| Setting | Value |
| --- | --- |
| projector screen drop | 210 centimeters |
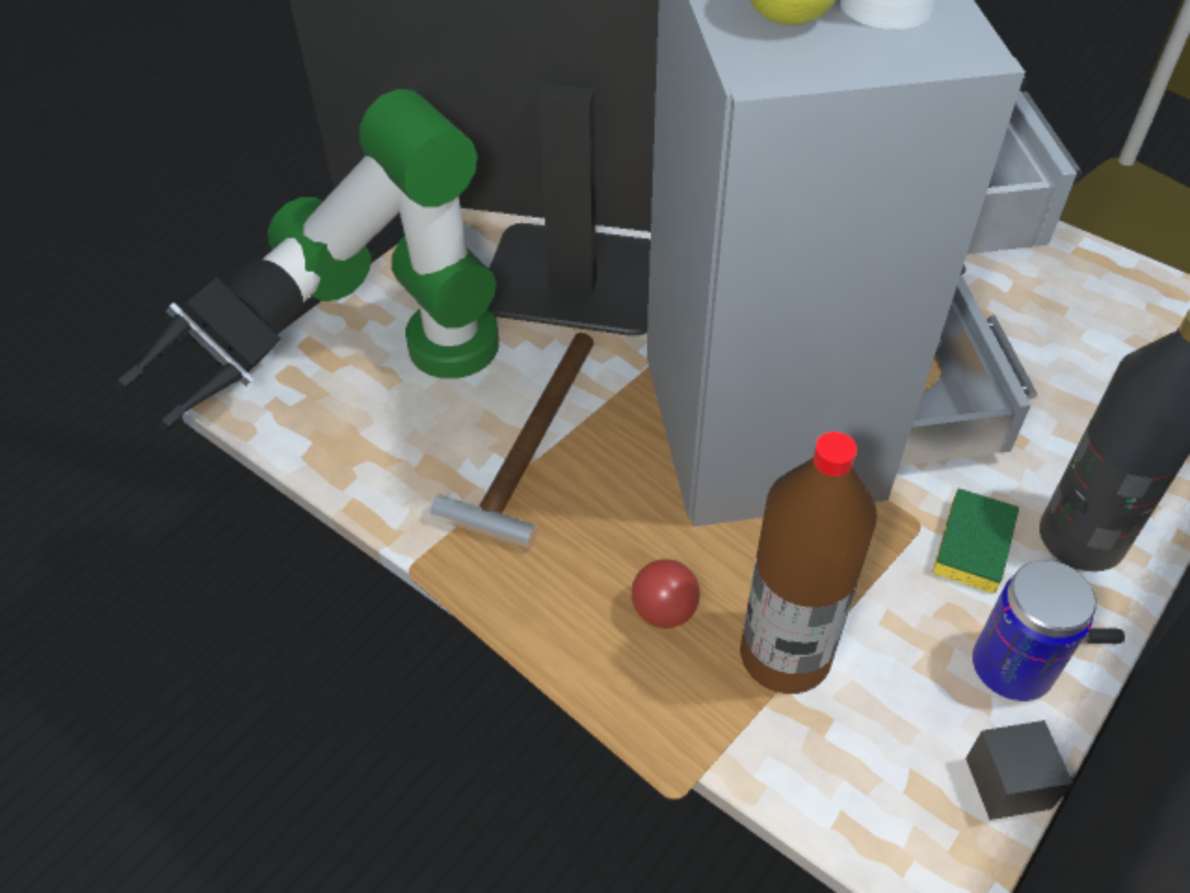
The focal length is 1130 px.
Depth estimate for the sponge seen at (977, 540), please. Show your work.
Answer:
Actual size ~ 6.2 cm
Edges: (945, 532), (1008, 549)
Apparent size = sqrt((1008 - 945)**2 + (549 - 532)**2) = 65 px
Distance from the camera = focal length * actual size / apparent size = 1130 * 6.2 / 65 = 107.8 cm
